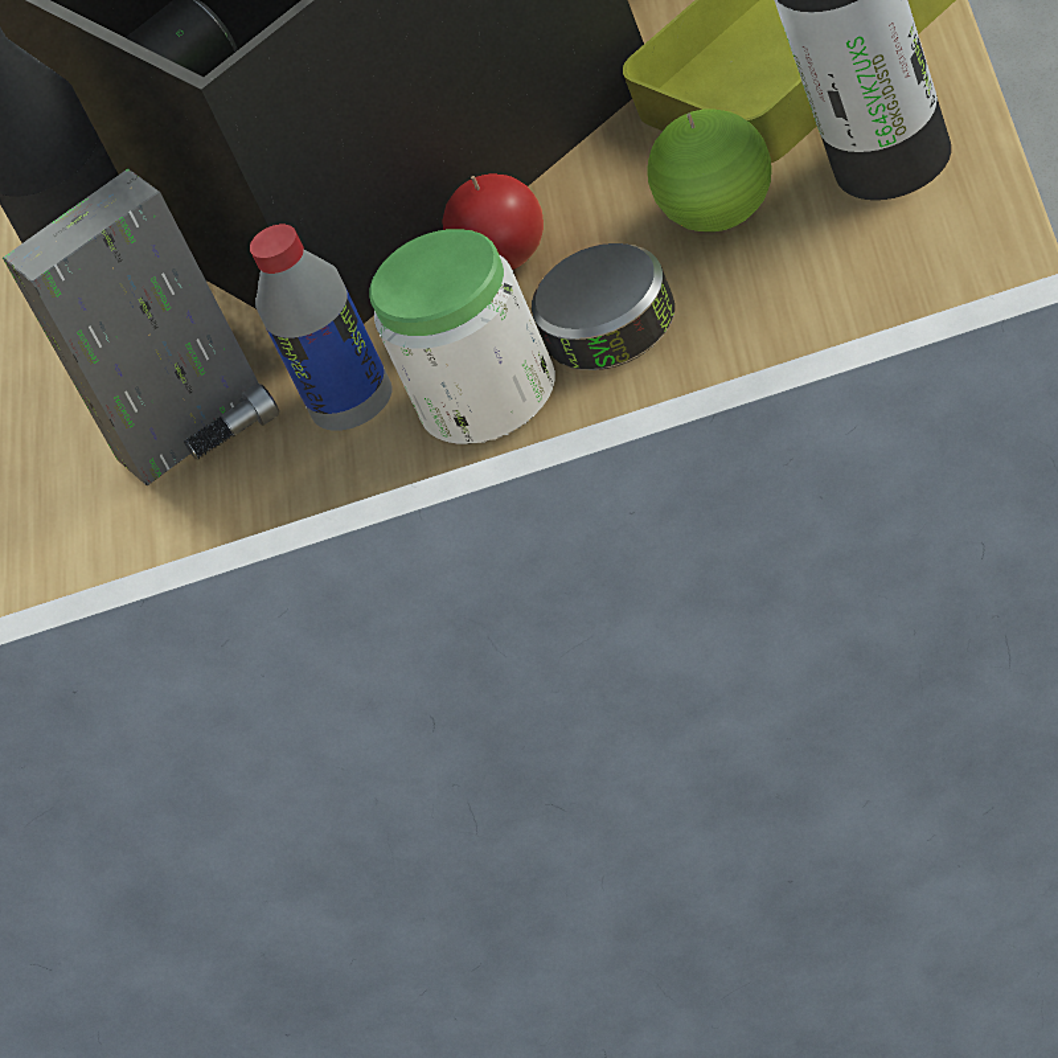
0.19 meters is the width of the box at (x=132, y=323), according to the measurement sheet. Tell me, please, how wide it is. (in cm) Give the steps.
Real span: about 19.0 cm (as stated)
There's nothing to calculate: the width is 19.0 cm.
